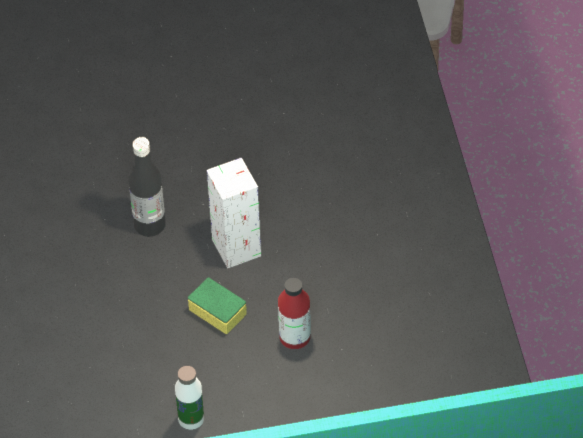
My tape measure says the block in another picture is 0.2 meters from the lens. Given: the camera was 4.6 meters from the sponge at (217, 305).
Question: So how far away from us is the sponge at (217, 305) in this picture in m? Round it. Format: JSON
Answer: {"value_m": 4.6}

